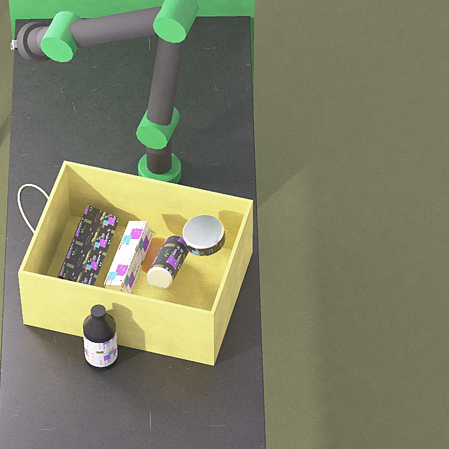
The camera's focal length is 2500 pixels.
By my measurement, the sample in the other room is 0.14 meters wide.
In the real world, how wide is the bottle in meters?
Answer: Roughly 0.06 meters.
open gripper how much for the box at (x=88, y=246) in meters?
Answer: Roughly 0.07 meters.
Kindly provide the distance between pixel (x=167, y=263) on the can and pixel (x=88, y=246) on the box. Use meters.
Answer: Roughly 0.2 meters.
